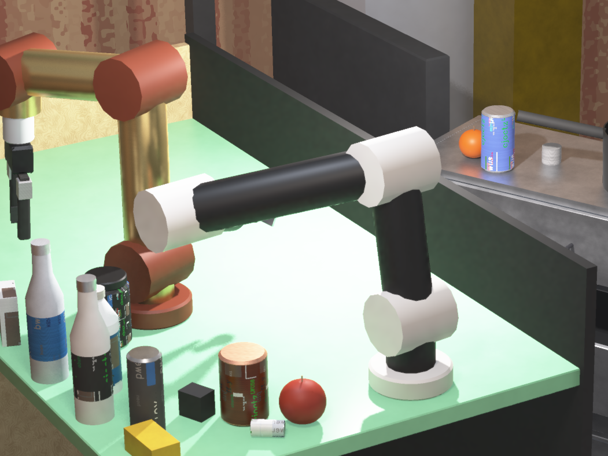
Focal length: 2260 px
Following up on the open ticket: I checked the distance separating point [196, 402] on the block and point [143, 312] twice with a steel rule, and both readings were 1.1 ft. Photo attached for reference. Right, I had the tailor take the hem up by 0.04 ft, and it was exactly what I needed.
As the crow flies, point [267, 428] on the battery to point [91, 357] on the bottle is 0.9 ft.
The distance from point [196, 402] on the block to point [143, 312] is 1.1 ft.
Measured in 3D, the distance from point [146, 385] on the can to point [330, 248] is 2.5 ft.
